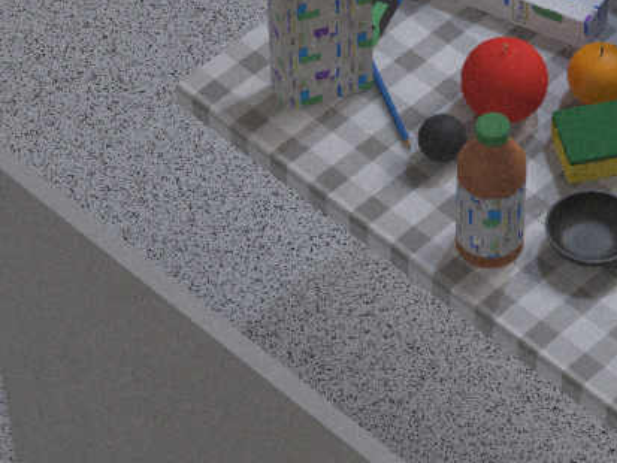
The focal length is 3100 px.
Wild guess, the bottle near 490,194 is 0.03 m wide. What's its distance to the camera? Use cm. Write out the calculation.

Actual span ≈ 6.0 cm
Opposite edges: (458, 189), (525, 191)
Apparent span = √((525 - 458)² + (191 - 189)²) = 67 px
Distance = focal length × actual span / apparent span = 3100 × 6.0 / 67 = 277.6 cm
